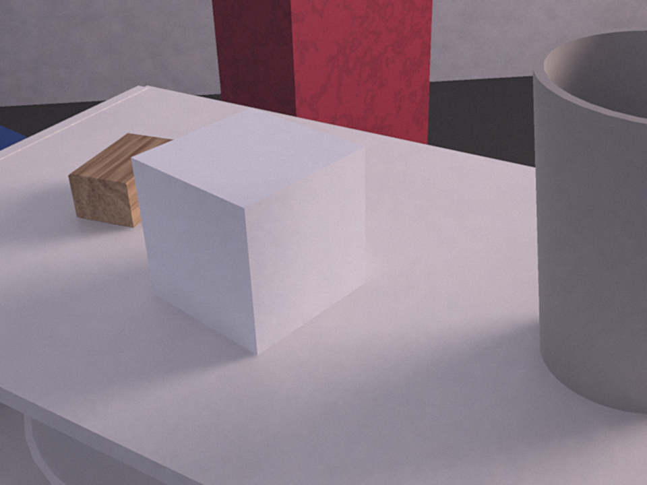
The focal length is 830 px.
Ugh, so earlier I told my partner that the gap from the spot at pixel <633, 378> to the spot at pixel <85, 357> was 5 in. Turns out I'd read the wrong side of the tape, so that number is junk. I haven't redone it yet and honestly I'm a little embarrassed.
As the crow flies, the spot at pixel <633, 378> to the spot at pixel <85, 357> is 7 in.
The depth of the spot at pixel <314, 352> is 11 in.
